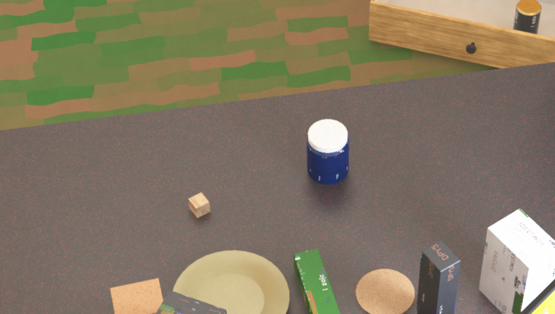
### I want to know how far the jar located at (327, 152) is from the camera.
2.27 m

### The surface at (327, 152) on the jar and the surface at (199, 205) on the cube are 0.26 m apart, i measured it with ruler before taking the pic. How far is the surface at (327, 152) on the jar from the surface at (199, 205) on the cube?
0.26 m

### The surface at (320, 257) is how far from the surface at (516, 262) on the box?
0.36 m

